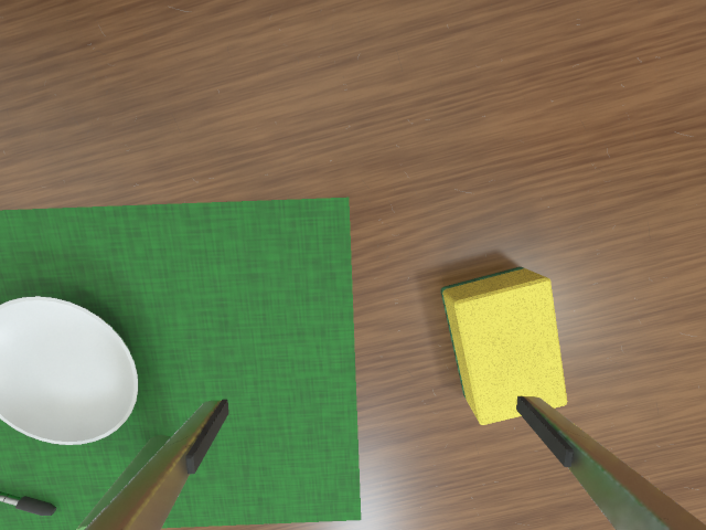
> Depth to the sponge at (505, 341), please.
I'd say 23.6 cm.
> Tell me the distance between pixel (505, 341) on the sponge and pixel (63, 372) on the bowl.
They're about 37.3 cm apart.
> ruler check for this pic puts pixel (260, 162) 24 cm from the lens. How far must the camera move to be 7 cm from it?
That would be 17 cm.
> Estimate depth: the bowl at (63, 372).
The camera is 27.1 cm from the bowl at (63, 372).
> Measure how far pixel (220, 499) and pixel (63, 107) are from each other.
I get 36.5 cm.
